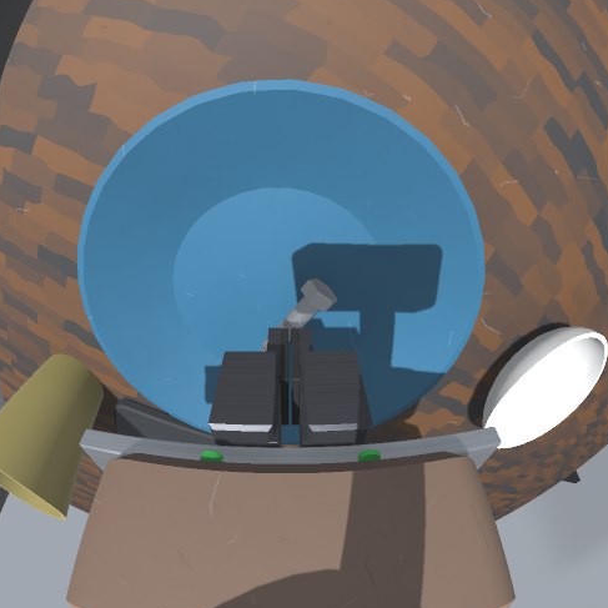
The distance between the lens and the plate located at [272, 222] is 0.107 m.
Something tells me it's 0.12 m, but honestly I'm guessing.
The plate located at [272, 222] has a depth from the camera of 0.107 m.
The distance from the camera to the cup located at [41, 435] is 0.097 m.
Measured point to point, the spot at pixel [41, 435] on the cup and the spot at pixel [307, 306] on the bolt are 0.144 m apart.
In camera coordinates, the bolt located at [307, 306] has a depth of 0.114 m.
